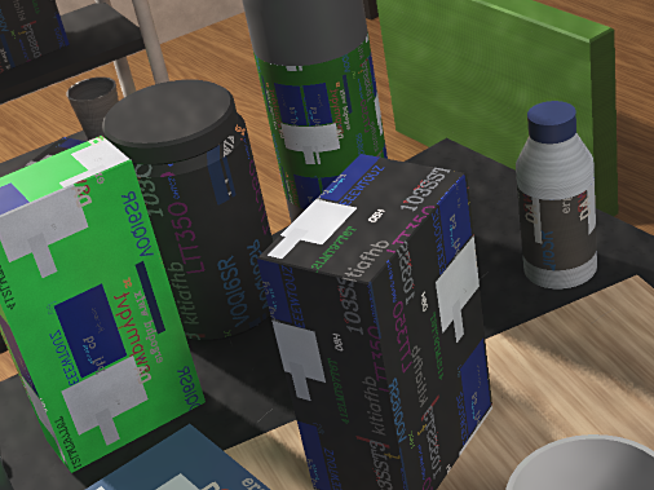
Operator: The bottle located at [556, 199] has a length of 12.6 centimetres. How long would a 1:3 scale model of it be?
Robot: 4.2 centimetres
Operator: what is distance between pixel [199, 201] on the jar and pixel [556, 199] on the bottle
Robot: 22.6 centimetres
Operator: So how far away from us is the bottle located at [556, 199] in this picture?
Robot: 81.1 centimetres
